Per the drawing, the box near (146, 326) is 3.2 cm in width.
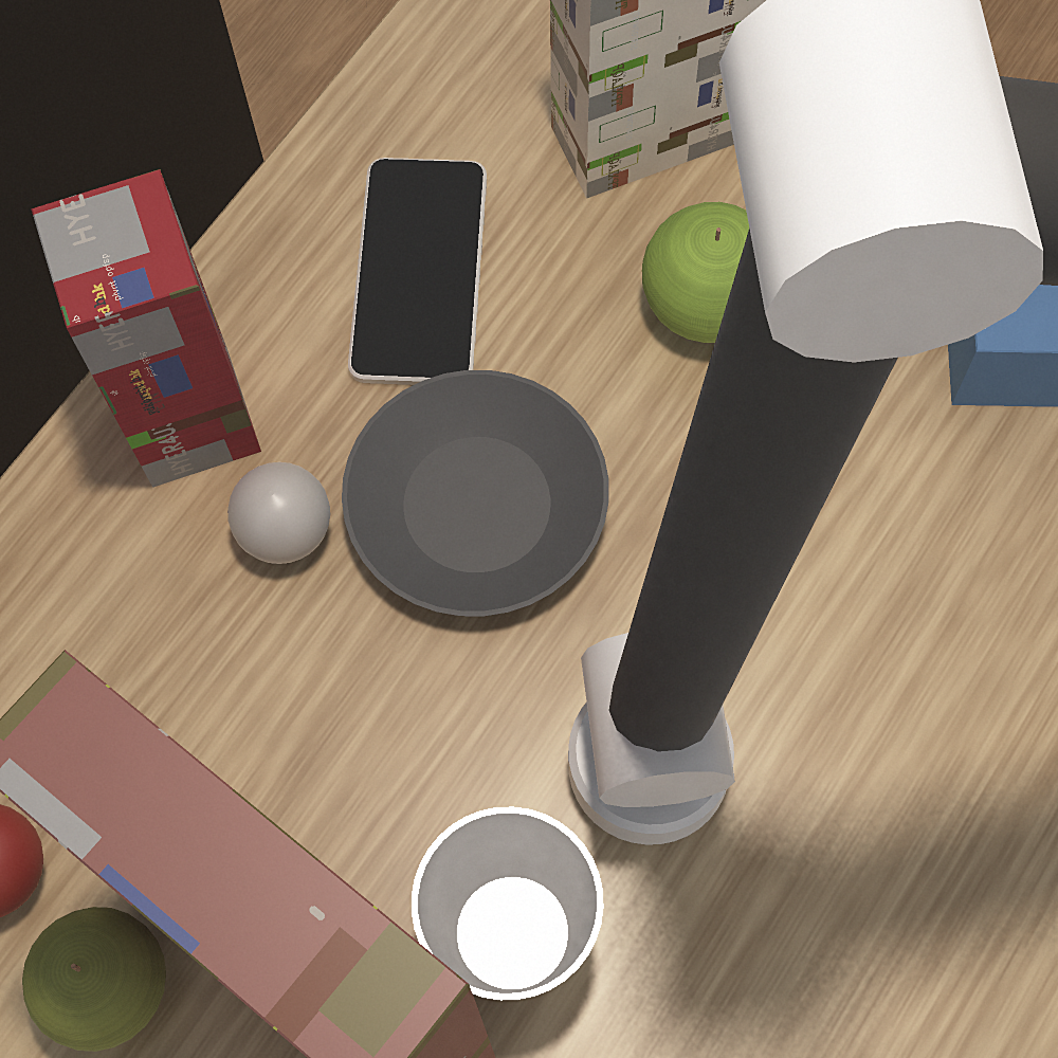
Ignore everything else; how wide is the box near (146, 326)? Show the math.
Physical size = 3.2 cm, as given
So the width is 3.2 cm.
